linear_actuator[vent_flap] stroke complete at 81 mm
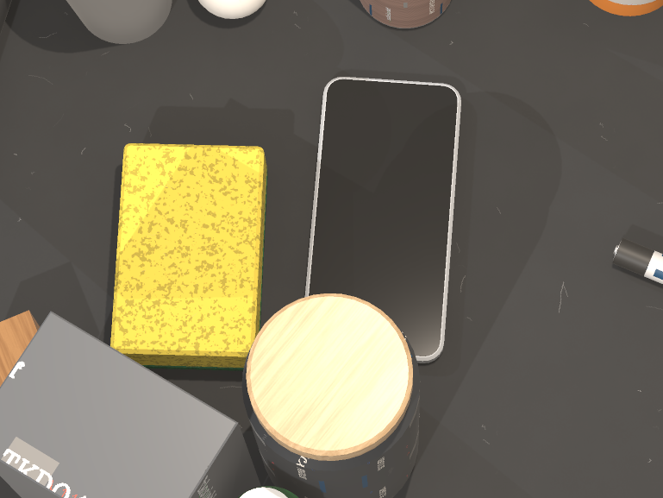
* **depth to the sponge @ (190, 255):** 1087 mm
